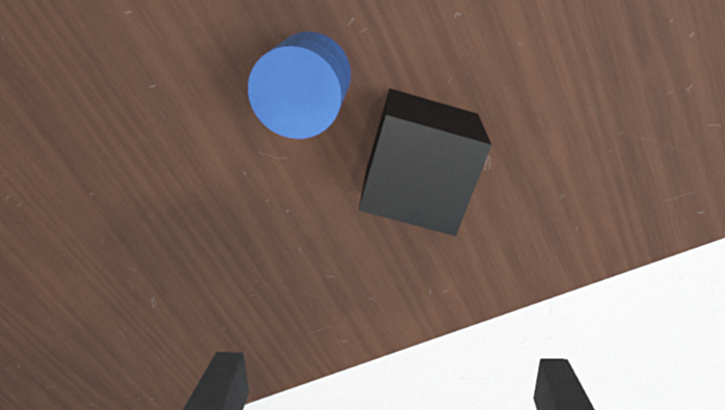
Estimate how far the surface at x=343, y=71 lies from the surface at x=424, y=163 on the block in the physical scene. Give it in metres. 0.048m
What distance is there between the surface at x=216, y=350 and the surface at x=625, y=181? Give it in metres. 0.231m
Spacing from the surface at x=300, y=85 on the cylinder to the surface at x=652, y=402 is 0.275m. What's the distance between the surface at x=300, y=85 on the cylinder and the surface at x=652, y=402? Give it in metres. 0.275m
